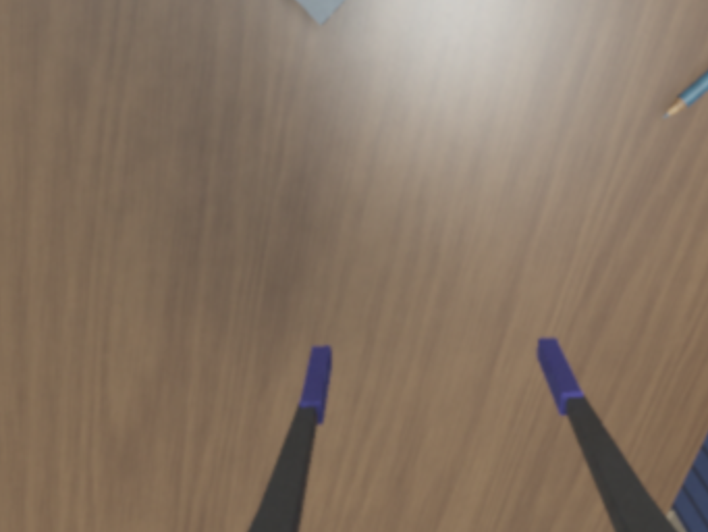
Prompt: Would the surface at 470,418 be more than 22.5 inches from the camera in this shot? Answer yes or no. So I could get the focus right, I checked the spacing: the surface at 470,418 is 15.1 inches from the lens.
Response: no

